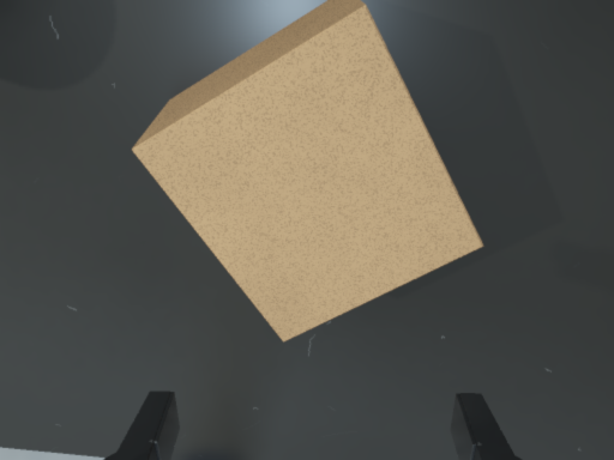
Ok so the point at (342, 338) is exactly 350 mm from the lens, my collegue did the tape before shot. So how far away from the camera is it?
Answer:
The point at (342, 338) has a depth from the camera of 350 mm.
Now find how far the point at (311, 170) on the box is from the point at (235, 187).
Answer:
A straight line from the point at (311, 170) on the box to the point at (235, 187) would be 31 mm long.
